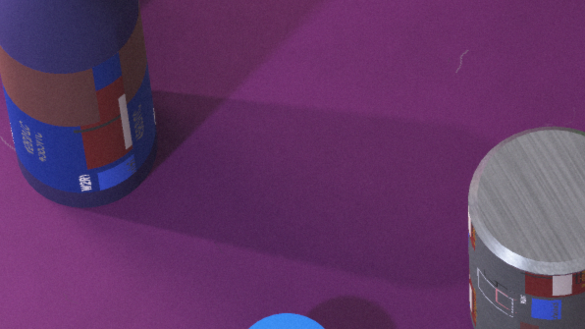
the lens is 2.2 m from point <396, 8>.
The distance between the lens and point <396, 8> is 2.2 m.
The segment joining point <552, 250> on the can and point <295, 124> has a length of 0.2 m.
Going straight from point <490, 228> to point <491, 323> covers 0.07 m.
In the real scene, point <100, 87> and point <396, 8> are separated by 0.2 m, point to point.
